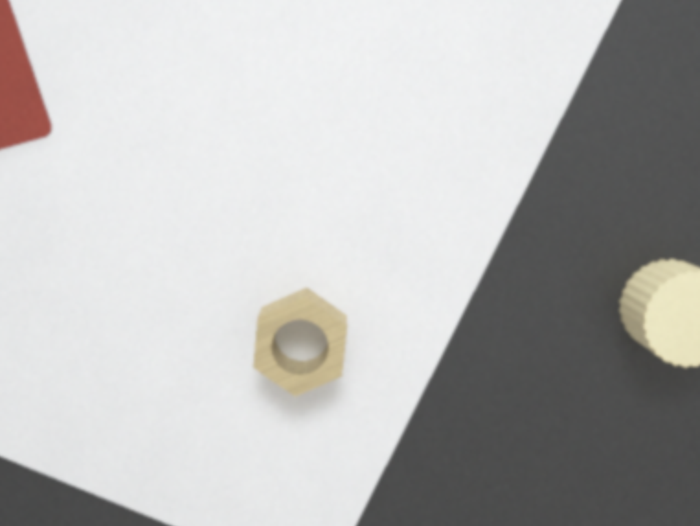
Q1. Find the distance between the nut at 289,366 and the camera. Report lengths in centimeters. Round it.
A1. Looks like 22 cm.

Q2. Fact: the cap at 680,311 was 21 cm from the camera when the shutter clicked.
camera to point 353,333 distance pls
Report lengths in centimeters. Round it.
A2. It's 23 cm away.

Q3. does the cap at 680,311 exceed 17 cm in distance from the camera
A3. Yes.

